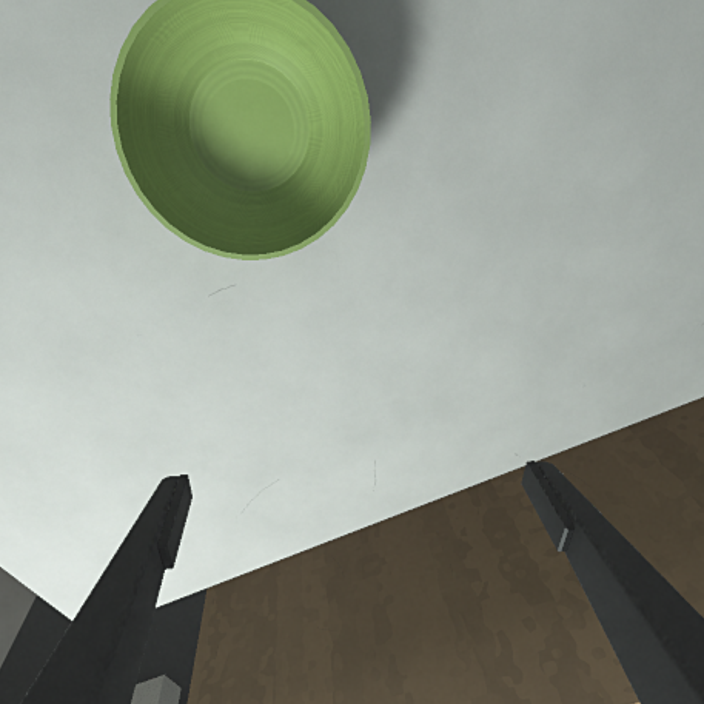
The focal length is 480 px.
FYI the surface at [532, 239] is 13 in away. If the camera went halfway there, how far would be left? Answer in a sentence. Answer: That would be 6.5 in.
